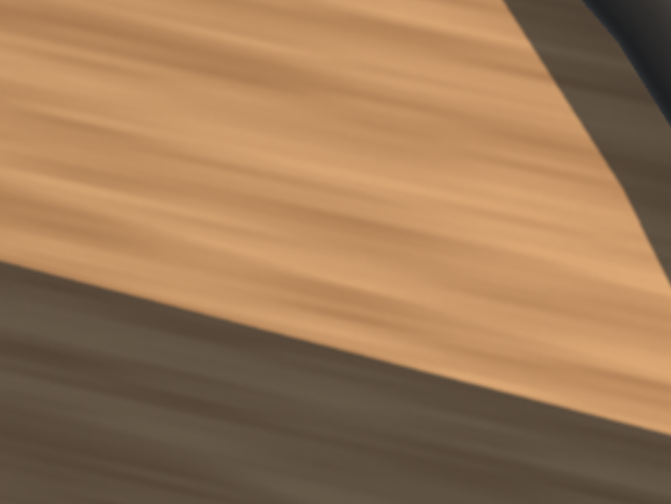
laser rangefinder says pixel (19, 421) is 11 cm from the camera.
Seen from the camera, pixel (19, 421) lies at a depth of 11 cm.
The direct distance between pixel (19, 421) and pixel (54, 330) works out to 0.7 cm.
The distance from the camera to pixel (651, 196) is 9.9 cm.
